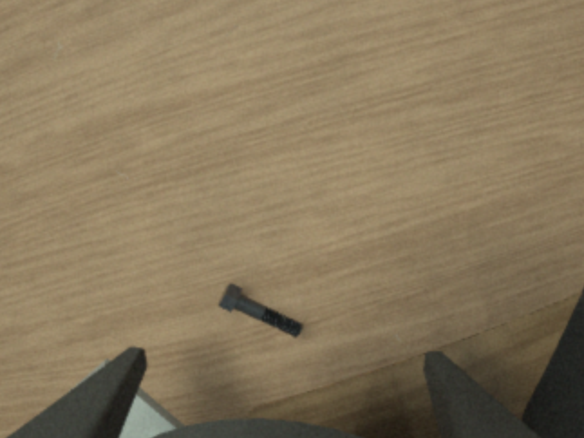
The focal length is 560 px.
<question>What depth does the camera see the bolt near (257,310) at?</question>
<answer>Around 0.19 m.</answer>
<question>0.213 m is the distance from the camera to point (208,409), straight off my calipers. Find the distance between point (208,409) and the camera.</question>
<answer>0.213 m.</answer>
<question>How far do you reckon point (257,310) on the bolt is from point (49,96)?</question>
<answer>Around 0.102 m.</answer>
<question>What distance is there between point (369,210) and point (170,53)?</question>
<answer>Around 0.083 m.</answer>
